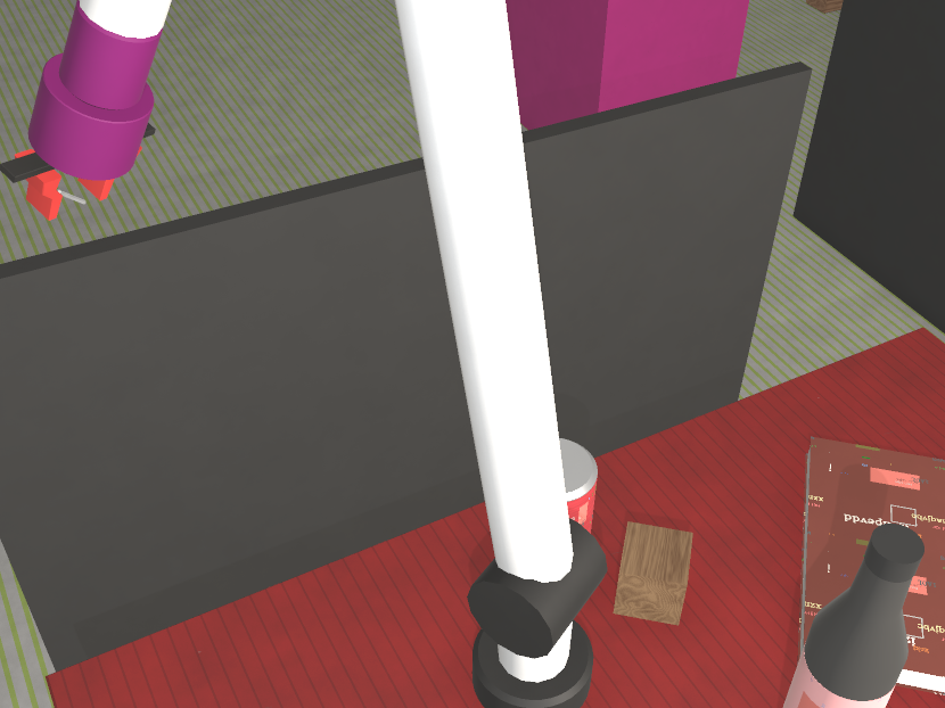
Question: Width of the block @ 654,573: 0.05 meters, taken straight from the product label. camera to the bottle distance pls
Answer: 0.679 meters

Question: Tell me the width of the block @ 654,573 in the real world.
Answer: 0.05 meters

